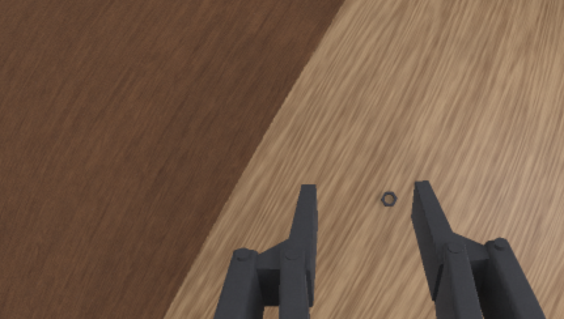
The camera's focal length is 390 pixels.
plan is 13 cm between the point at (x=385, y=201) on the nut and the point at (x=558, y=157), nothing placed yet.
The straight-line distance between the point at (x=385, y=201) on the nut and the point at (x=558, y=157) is 22.7 cm.
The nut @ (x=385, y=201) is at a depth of 42.2 cm.
